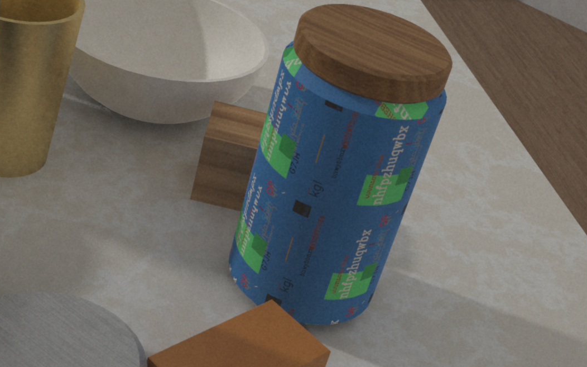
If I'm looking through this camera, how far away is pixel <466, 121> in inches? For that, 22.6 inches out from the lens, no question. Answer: 22.6 inches
